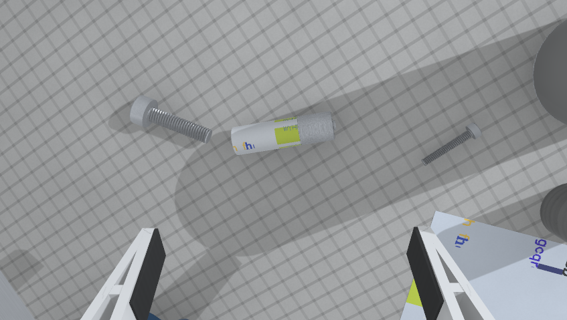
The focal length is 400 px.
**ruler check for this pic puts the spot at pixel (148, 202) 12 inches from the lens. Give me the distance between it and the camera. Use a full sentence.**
The z-distance from the camera to the spot at pixel (148, 202) is 12 inches.

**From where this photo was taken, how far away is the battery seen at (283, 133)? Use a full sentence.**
The depth at the battery seen at (283, 133) is 10.4 inches.

